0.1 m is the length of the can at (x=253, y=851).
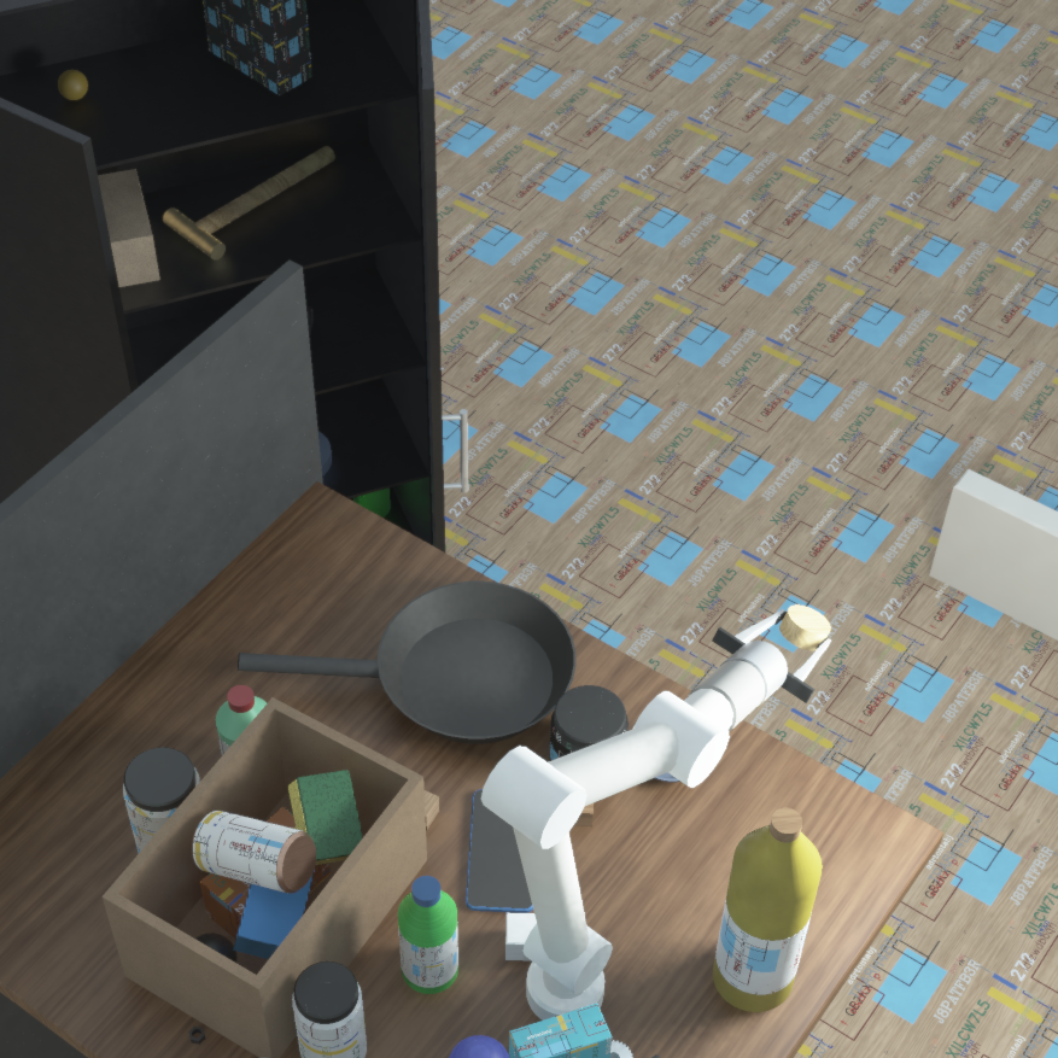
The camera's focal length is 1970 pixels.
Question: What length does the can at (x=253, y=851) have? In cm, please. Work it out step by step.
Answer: Actual size = 10.0 cm (given)
So the length is 10.0 cm.
